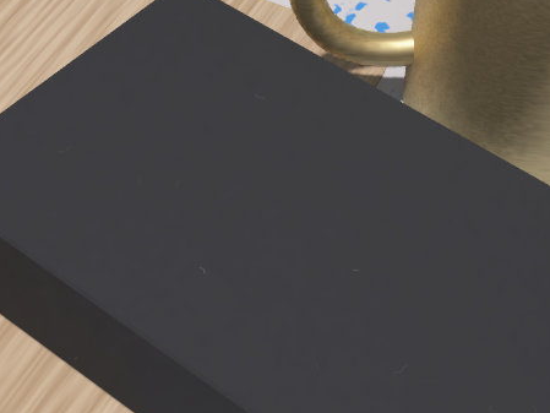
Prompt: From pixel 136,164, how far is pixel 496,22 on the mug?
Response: Approximately 9.9cm

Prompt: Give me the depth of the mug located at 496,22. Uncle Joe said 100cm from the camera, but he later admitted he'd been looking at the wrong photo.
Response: Approximately 38.6cm

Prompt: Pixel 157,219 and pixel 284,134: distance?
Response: Approximately 4.4cm

